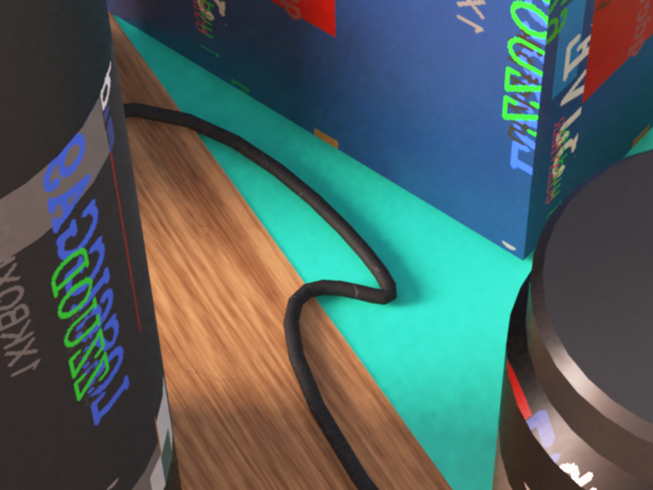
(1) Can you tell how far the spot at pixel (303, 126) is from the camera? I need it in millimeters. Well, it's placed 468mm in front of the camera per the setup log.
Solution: 468mm
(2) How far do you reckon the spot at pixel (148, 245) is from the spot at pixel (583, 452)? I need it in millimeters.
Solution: Approximately 174mm
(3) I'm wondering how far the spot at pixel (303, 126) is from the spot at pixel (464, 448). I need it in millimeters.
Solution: Approximately 104mm
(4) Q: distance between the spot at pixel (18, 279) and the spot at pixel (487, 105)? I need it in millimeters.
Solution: Approximately 164mm
